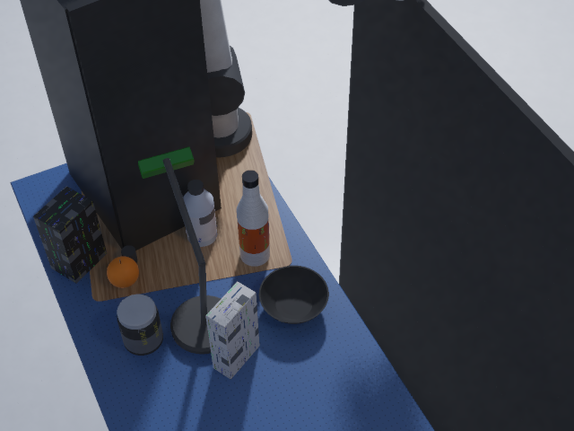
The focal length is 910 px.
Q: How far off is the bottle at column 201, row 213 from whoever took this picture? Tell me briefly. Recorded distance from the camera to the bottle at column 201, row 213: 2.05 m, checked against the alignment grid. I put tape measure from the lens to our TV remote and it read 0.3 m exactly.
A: You said it's 2.05 m.
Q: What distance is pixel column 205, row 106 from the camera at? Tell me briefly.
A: The depth is 1.95 m.
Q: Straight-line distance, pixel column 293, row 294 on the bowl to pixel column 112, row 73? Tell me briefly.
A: 0.65 m
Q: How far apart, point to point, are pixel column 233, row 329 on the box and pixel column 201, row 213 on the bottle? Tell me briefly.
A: 0.35 m
